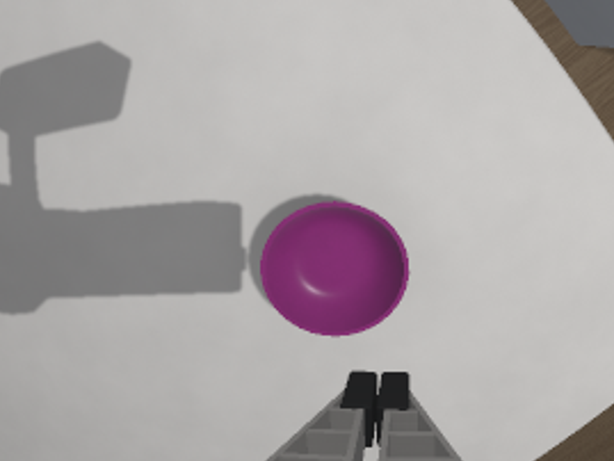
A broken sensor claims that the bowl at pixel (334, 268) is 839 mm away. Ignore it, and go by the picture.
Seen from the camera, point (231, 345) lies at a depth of 324 mm.
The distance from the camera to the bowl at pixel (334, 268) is 293 mm.
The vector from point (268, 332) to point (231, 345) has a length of 28 mm.
